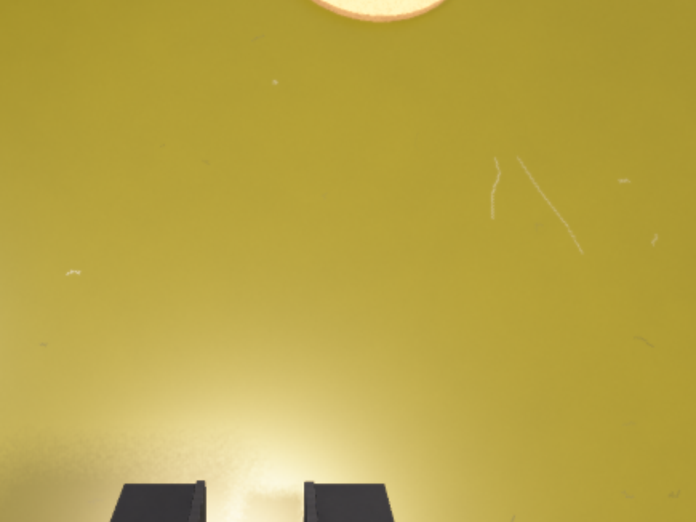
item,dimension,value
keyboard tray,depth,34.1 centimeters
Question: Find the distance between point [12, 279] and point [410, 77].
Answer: 17 centimeters

